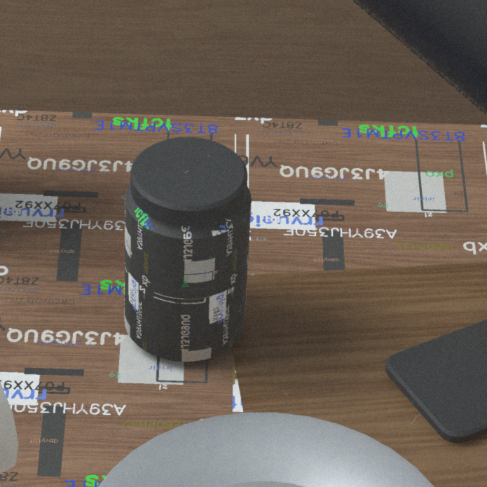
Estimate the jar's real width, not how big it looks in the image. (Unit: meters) About 0.07 m.
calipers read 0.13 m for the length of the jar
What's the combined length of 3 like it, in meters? 0.39 m.
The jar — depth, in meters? About 1.23 m.
